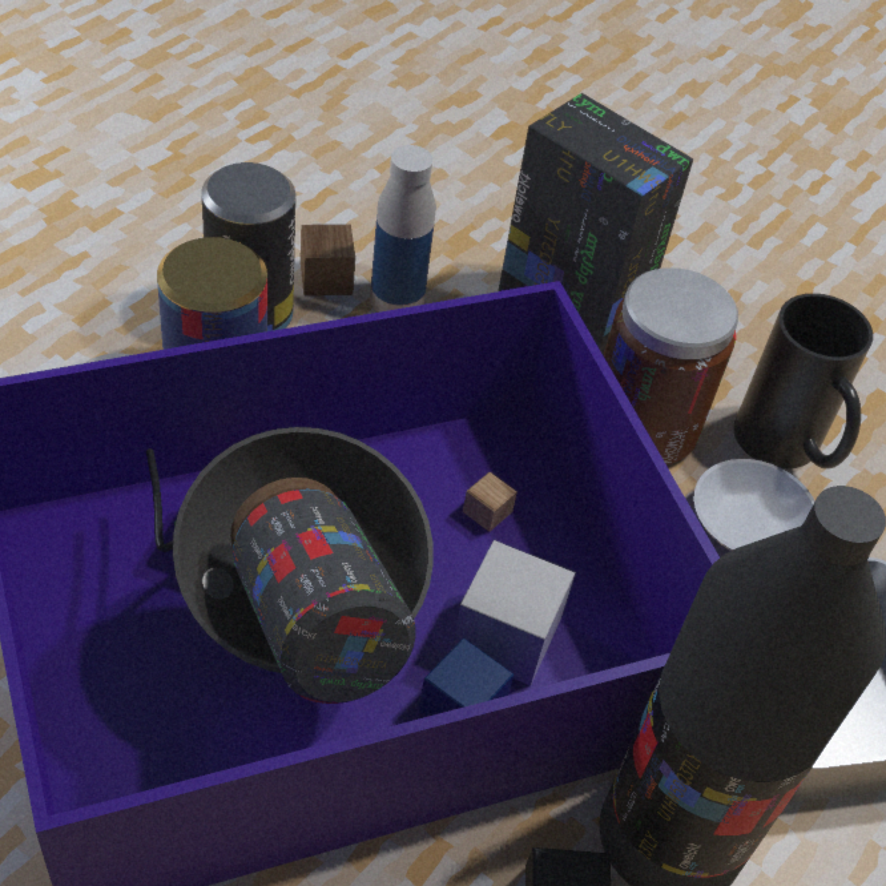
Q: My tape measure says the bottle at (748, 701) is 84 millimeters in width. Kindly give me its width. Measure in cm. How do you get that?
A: Physical size = 8.4 cm (given)
No estimate is needed, so the answer is 8.4 cm.
